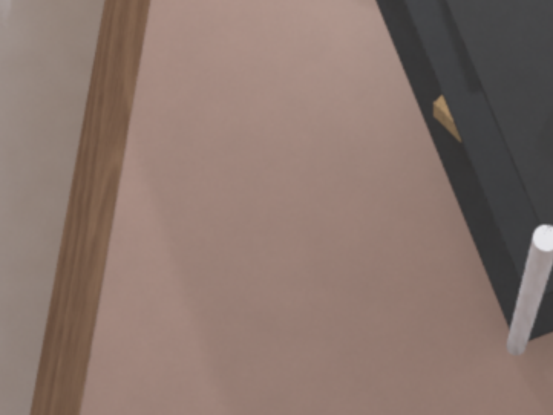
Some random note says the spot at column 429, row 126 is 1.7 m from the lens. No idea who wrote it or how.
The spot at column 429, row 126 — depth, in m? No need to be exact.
The camera is 1.5 m from the spot at column 429, row 126.
